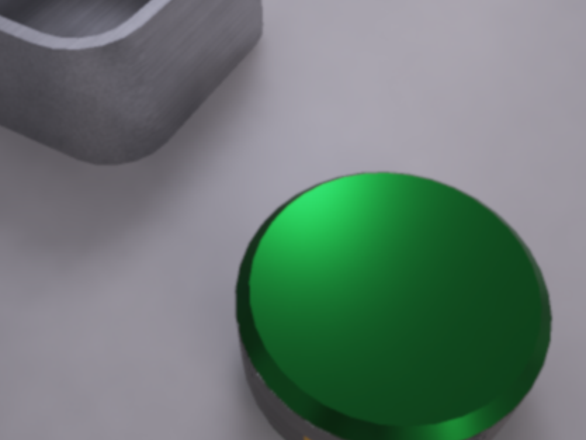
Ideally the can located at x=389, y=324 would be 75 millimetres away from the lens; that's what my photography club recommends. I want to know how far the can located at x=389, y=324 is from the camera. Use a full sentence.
The can located at x=389, y=324 is at a depth of 163 millimetres.
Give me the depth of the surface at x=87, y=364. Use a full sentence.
The camera is separated from the surface at x=87, y=364 by 195 millimetres.
